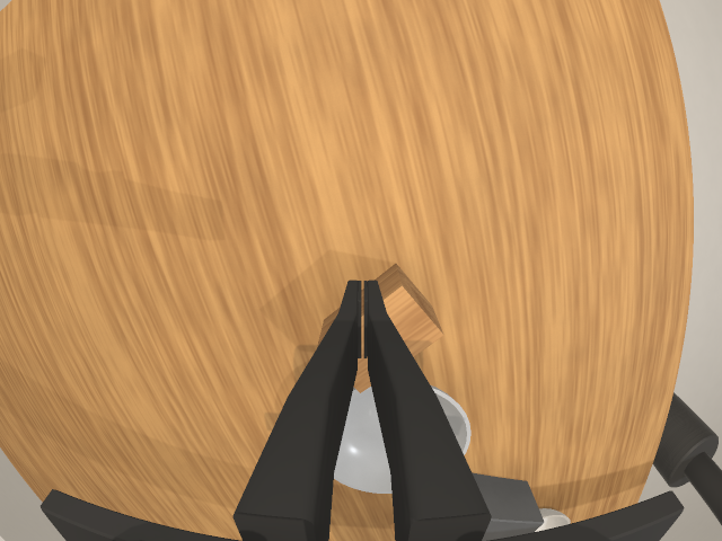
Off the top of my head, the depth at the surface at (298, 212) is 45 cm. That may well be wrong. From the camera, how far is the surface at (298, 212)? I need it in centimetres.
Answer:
Approximately 22.8 cm.
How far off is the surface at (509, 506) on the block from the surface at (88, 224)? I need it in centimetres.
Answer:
Approximately 41.5 cm.
